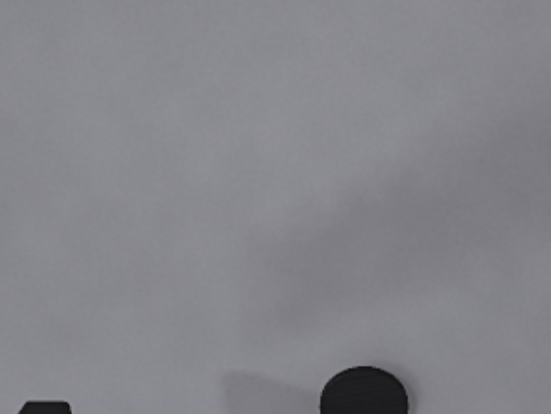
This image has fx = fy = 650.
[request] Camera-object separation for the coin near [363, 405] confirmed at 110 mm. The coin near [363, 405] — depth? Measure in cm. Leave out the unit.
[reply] 11
